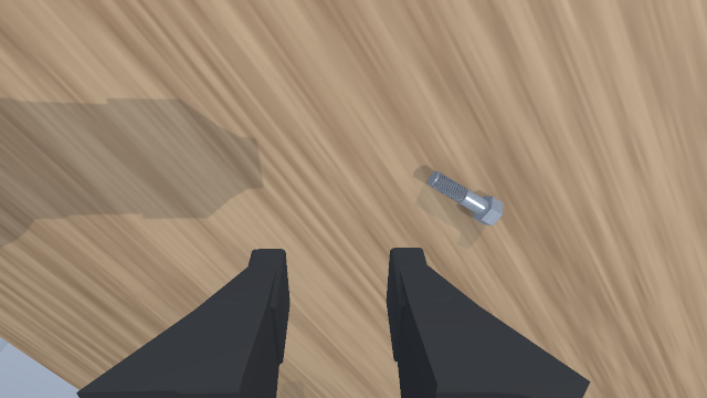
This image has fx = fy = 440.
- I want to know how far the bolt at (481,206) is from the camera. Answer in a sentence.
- Seen from the camera, the bolt at (481,206) lies at a depth of 15.6 cm.
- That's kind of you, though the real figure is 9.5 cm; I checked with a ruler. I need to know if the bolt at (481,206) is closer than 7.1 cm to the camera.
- No
